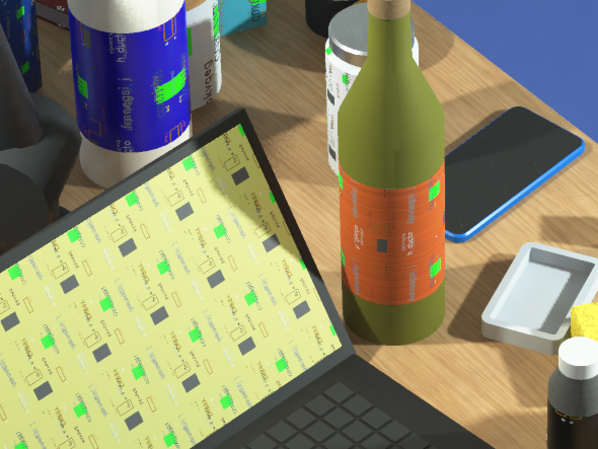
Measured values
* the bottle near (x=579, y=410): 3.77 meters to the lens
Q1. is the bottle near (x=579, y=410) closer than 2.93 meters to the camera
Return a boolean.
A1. False

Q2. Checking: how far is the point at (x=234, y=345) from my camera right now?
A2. Approximately 3.87 meters.

